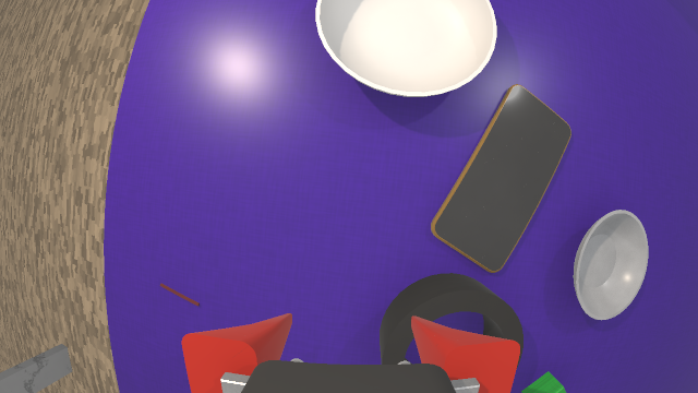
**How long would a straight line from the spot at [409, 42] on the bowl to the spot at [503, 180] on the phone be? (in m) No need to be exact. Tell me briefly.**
Roughly 0.14 m.

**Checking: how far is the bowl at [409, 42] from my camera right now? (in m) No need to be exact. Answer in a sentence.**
The depth is 0.24 m.

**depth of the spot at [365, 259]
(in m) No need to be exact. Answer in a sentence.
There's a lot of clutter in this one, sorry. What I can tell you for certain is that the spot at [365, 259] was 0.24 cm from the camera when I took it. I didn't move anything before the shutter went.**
About 0.24 m, going by the photo. Is 0.24 cm a typo?

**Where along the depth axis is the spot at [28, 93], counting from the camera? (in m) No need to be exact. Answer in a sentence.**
The depth is 1.13 m.

